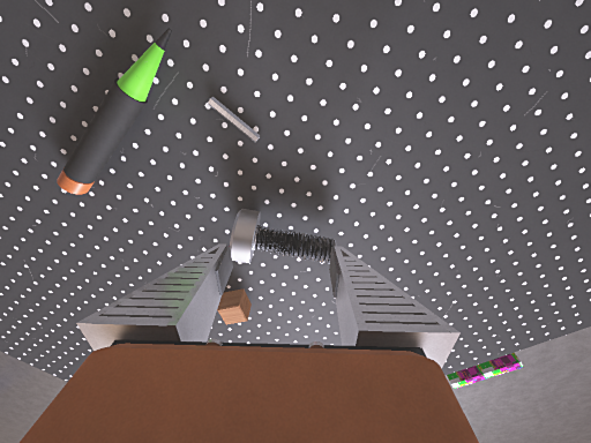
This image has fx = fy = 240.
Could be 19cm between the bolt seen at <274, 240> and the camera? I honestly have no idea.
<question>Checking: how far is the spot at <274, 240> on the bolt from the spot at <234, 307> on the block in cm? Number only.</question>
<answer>8.1</answer>
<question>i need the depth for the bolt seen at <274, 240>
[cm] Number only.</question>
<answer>16.8</answer>
